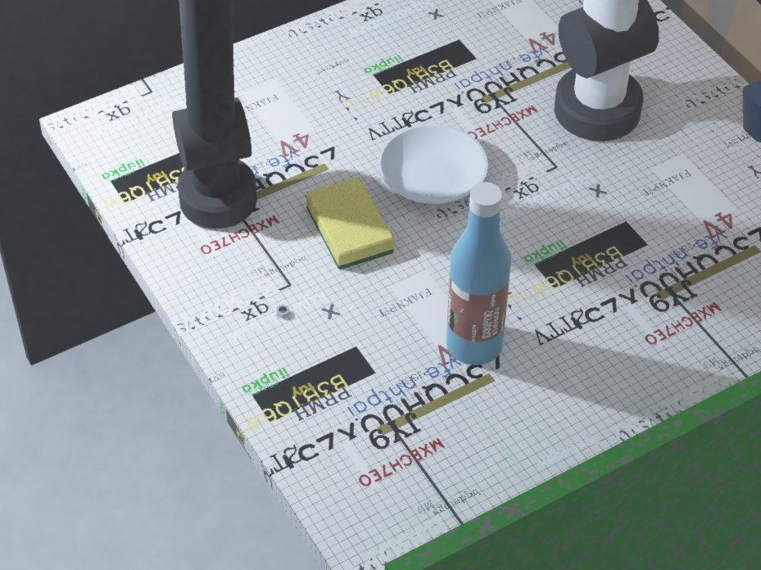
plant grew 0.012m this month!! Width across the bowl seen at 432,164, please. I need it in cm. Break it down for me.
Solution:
Distance from the camera ≈ 192.8 cm
Opposite edges: (378, 164), (487, 164)
Apparent size = 487 - 378 = 109 px
Focal length ≈ 1690 px
True size = distance from the camera * apparent size / focal length = 192.8 * 109 / 1690 = 12.4 cm
